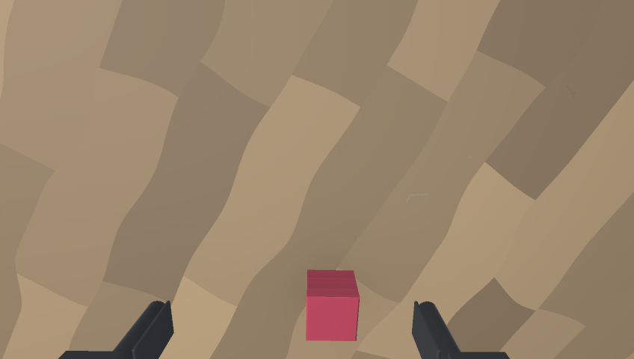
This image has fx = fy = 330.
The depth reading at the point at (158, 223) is 5.9 inches.
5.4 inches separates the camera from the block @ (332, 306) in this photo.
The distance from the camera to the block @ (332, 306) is 5.4 inches.
